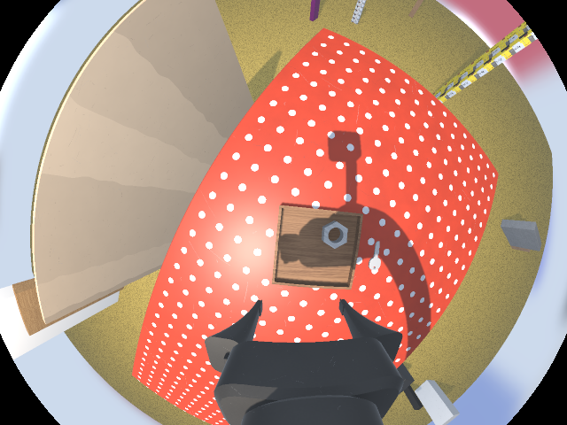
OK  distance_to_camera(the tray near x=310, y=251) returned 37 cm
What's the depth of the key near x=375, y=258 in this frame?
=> About 36 cm
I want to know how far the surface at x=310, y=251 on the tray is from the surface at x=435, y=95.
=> About 229 cm
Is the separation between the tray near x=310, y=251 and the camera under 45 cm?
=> Yes
